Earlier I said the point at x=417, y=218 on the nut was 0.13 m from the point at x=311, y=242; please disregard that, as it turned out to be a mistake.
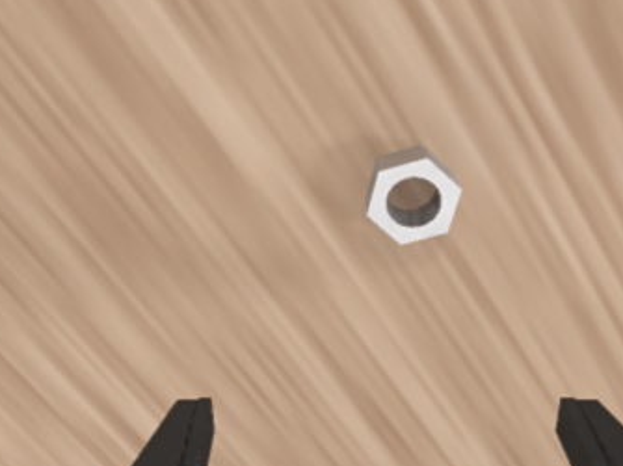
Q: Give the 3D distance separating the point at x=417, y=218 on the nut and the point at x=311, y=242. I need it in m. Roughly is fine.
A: roughly 0.02 m
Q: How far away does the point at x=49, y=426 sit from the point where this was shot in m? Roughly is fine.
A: roughly 0.17 m
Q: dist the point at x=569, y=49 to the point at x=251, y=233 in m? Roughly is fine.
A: roughly 0.07 m
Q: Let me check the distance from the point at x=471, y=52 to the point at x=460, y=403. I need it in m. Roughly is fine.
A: roughly 0.08 m
